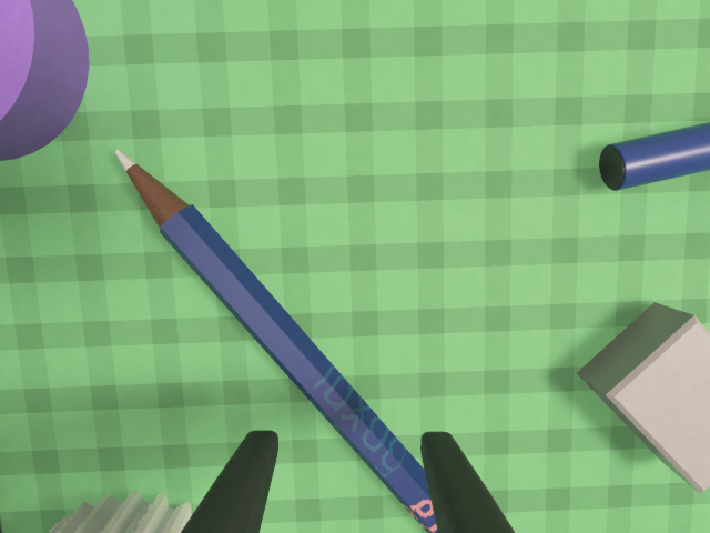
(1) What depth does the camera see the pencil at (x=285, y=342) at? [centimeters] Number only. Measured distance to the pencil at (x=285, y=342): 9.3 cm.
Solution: 9.3
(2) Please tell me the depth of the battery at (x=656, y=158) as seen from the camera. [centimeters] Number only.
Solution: 8.8
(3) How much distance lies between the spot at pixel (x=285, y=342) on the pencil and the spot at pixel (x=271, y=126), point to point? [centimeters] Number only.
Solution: 4.3
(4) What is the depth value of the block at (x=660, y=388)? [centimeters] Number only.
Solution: 9
